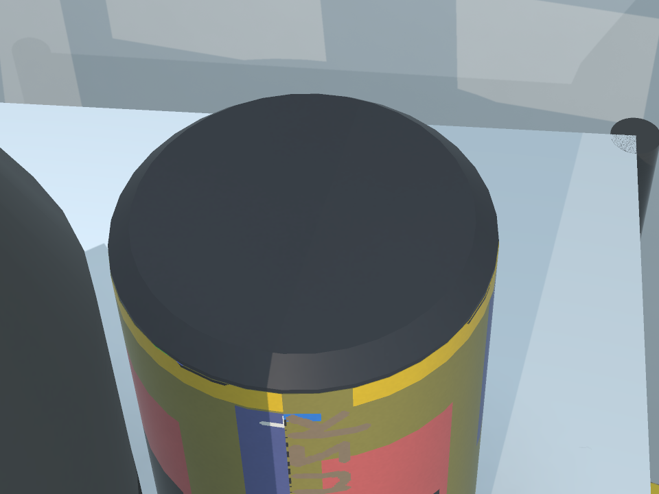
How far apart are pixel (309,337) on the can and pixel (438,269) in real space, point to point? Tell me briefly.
Looks like 2.5 centimetres.
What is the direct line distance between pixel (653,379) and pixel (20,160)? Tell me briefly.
69.8 centimetres
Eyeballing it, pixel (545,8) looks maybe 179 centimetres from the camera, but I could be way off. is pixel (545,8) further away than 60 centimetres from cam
Yes
